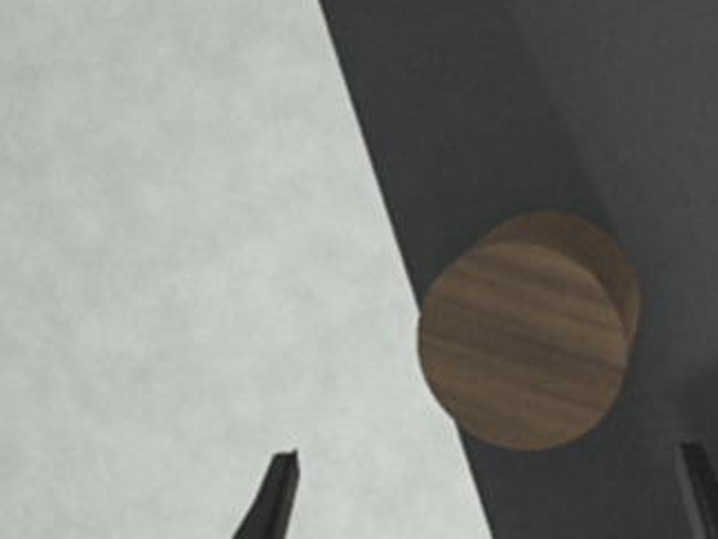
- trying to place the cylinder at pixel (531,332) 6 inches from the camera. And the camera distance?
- 8 inches
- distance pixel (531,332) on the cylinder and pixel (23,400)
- 47 inches
